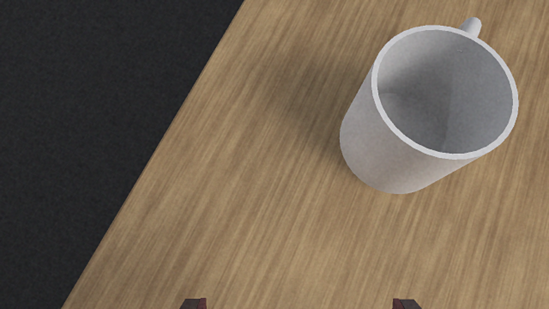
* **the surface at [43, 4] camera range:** 1312 millimeters
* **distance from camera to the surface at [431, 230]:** 267 millimeters
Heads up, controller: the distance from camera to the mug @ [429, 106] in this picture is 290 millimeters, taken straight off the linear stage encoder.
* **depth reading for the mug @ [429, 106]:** 290 millimeters
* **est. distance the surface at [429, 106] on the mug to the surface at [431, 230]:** 90 millimeters
